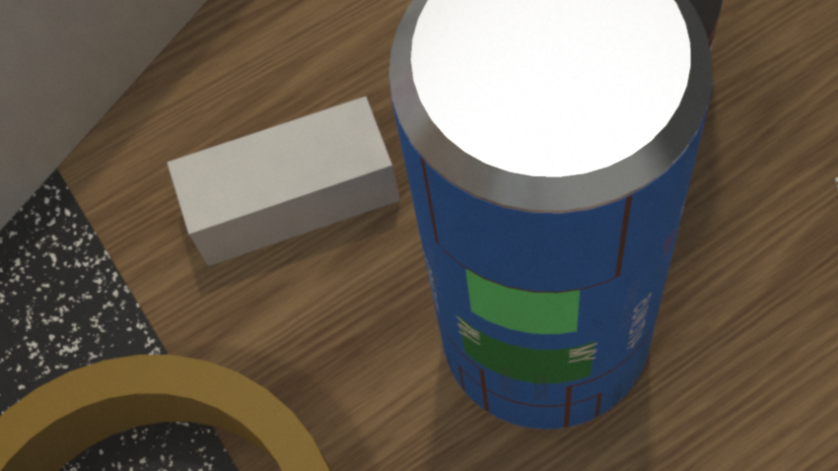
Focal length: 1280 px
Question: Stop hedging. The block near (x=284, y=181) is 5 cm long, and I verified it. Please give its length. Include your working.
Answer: True size = 5.0 cm (as stated)
So the length is 5.0 cm.
